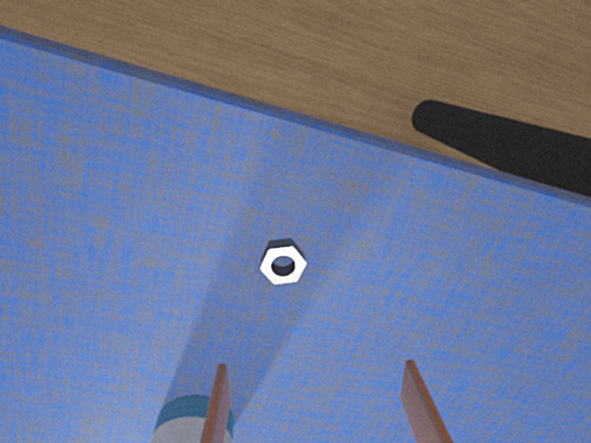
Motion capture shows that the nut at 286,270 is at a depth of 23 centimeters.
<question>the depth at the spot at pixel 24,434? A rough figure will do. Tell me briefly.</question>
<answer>The spot at pixel 24,434 has a depth from the camera of 28 centimeters.</answer>
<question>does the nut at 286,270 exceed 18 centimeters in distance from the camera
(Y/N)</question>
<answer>Y</answer>
